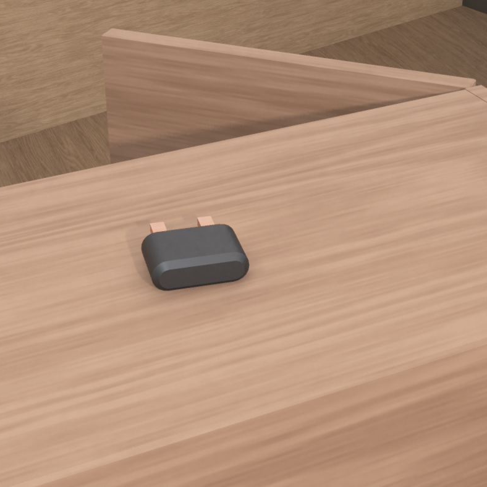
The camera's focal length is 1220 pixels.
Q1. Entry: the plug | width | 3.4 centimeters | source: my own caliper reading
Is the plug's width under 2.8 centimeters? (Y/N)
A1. N.

